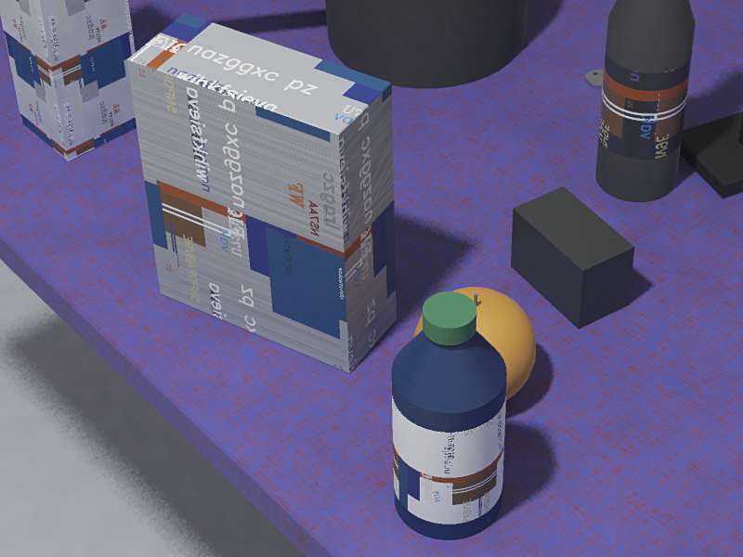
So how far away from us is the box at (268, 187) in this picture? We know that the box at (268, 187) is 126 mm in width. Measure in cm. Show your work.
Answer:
Actual size = 12.6 cm (from the question)
Endpoints: (146, 195), (393, 190)
Apparent size = sqrt((393 - 146)**2 + (195 - 190)**2) = 247 px
Focal length ~ 1720 px
Depth = focal length * actual size / apparent size = 1720 * 12.6 / 247 = 87.7 cm
